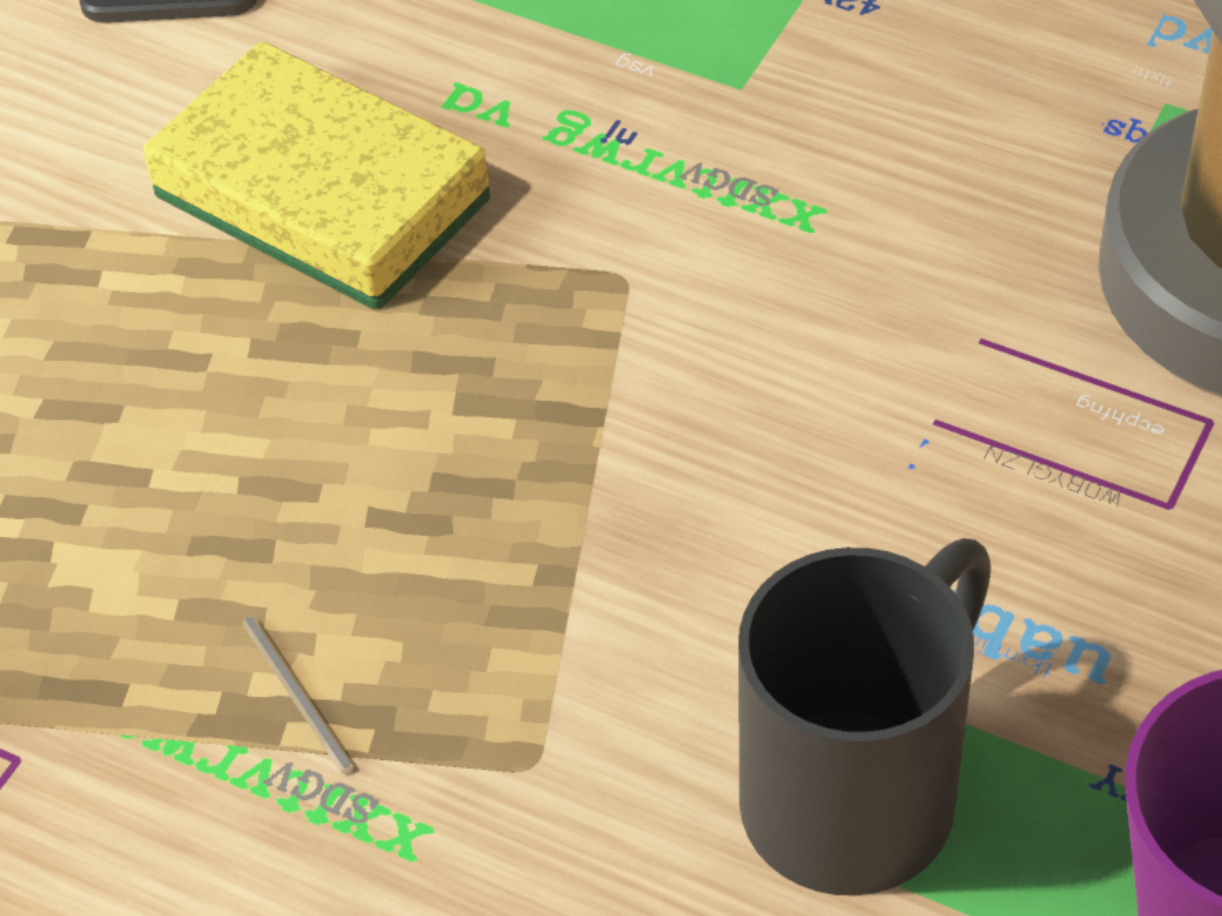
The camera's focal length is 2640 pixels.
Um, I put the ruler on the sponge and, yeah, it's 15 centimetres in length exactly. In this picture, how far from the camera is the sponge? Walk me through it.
True size ≈ 15.0 cm (from the question)
Edges: (188, 104), (448, 239)
Size in the image = sqrt((448 - 188)^2 + (239 - 104)^2) = 293 px
Depth = focal length * true size / size in the image = 2640 * 15.0 / 293 = 135.2 cm
